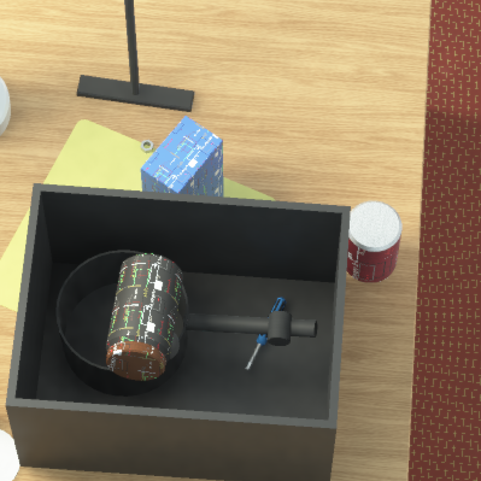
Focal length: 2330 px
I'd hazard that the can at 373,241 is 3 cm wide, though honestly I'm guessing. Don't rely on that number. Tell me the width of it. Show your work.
Depth ≈ 305.4 cm
Edges: (348, 240), (399, 243)
Apparent size = √((399 - 348)² + (243 - 240)²) = 51 px
Physical size = depth · apparent size / focal length = 305.4 · 51 / 2330 = 6.7 cm
